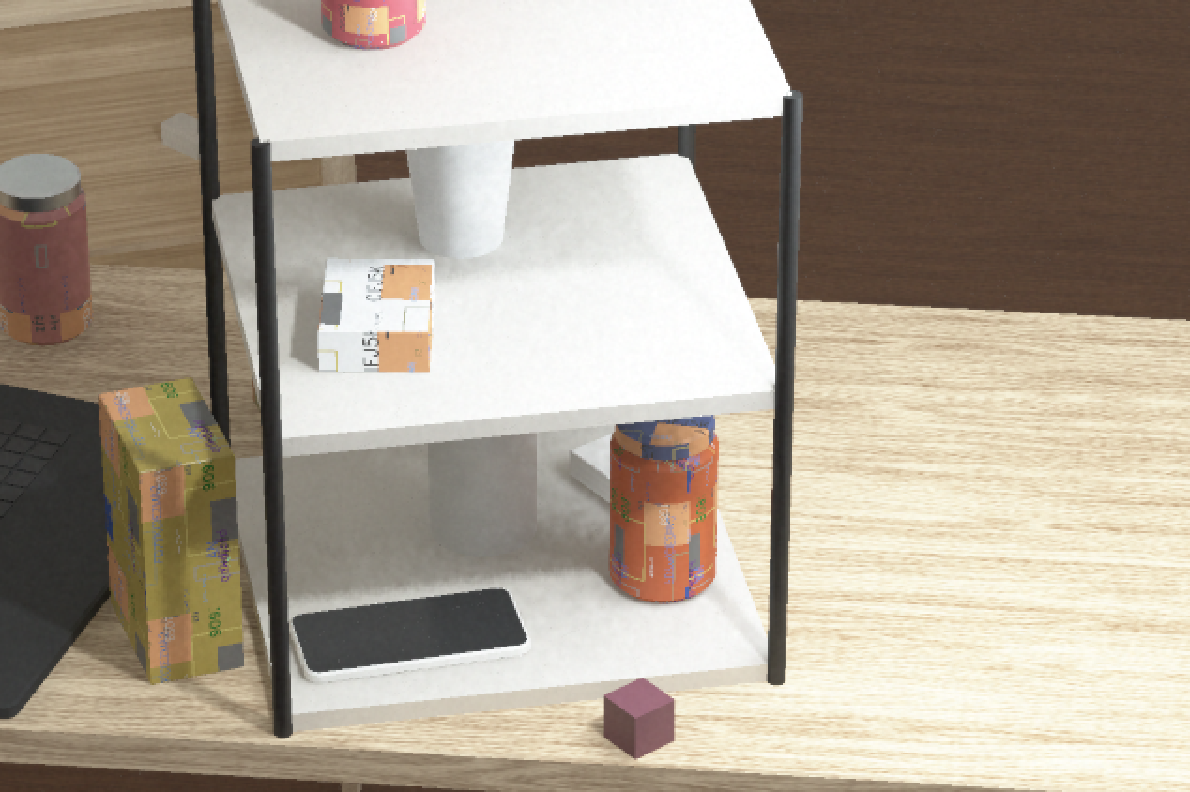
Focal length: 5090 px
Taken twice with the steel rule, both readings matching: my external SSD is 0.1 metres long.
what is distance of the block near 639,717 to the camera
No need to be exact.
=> Roughly 3.2 metres from the viewpoint.
